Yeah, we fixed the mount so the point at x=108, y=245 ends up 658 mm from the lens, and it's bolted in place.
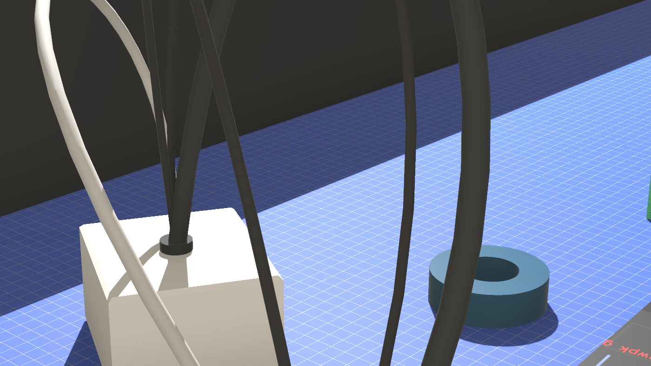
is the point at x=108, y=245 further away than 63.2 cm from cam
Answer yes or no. yes
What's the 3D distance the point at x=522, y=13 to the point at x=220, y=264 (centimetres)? 77 cm
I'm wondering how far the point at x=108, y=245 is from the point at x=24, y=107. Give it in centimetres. I get 24.7 cm.
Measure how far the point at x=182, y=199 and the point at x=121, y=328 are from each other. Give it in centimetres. I get 7.2 cm.
